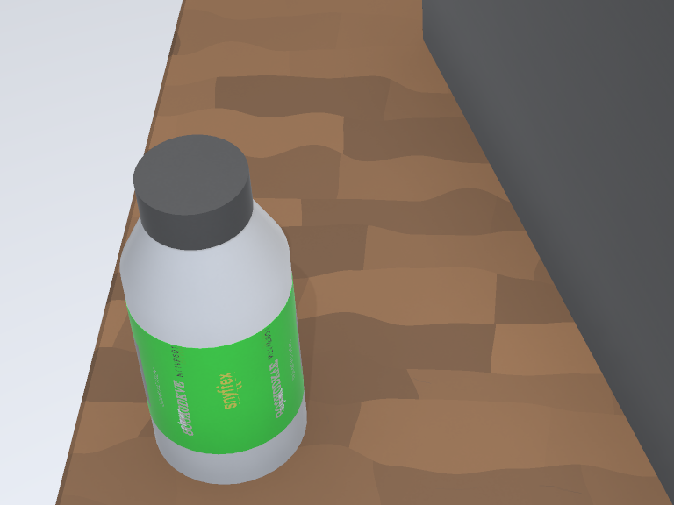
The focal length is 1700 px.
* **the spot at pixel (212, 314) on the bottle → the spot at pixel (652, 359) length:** 12.4 cm
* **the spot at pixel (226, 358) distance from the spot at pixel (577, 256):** 12.1 cm
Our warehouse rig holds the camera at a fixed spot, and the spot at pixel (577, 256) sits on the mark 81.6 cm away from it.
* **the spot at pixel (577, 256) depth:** 81.6 cm
